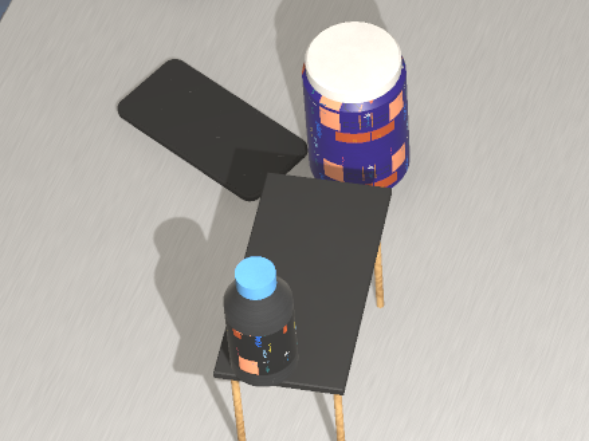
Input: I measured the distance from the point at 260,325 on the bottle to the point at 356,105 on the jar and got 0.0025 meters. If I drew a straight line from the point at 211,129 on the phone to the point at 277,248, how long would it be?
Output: approx 0.26 meters
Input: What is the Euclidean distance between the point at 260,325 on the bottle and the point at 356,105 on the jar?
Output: 0.0025 meters can't be right. It looks like about 0.3 meters.
